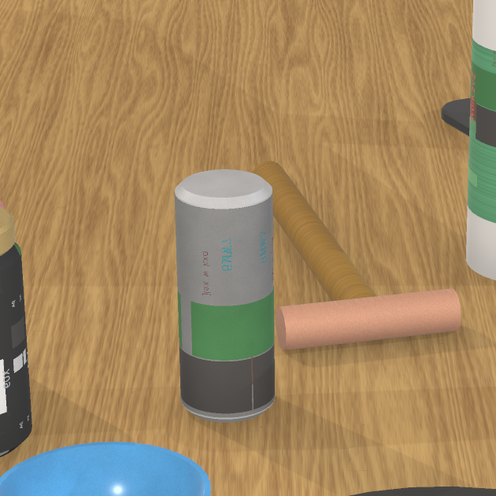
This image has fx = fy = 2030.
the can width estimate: 2 inches
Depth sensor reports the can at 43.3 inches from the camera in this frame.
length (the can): 5.5 inches
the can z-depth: 43.3 inches
